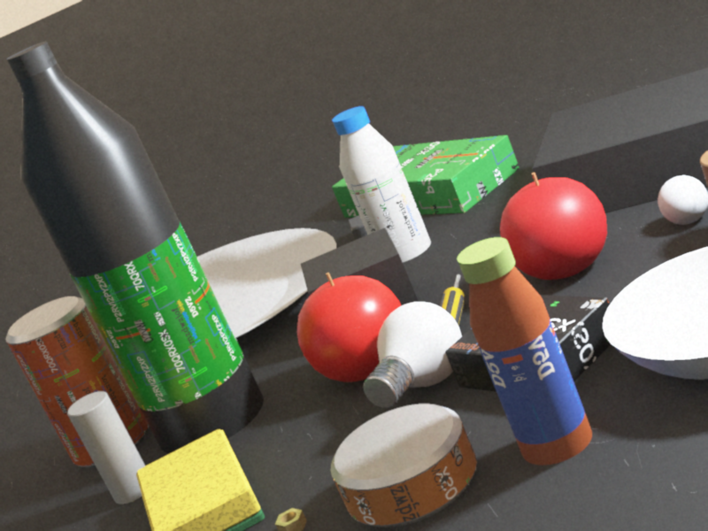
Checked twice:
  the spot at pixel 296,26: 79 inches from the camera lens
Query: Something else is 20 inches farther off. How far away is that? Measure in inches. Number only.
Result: 99
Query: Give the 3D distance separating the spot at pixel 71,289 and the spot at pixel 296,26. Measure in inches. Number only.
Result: 37.8
